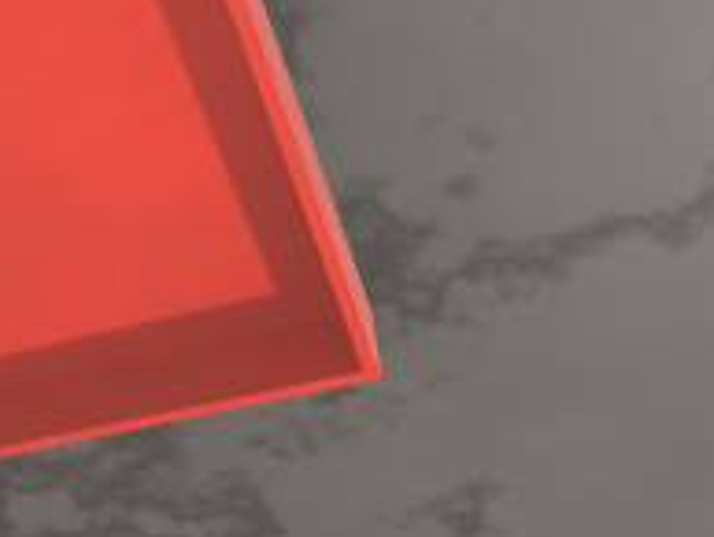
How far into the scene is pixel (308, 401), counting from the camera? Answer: 325 mm
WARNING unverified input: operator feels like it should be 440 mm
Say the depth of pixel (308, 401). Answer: 325 mm
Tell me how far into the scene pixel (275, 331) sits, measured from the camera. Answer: 304 mm
